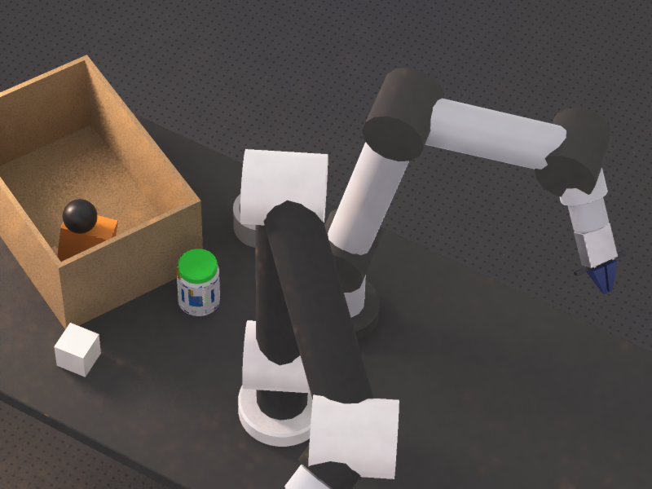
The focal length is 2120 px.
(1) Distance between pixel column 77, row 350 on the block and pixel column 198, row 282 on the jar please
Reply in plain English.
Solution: Around 22 cm, point to point.
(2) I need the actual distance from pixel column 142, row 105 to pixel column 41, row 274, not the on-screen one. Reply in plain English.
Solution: Around 128 cm.
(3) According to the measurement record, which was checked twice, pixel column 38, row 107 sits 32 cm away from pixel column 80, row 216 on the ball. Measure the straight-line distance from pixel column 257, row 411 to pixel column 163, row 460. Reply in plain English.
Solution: It comes to 18 cm.
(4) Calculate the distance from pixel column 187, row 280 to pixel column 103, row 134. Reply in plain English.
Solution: I get 44 cm.
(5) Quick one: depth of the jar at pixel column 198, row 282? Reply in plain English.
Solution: It's 364 cm away.
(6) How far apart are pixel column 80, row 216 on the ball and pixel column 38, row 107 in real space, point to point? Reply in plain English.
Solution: 32 cm
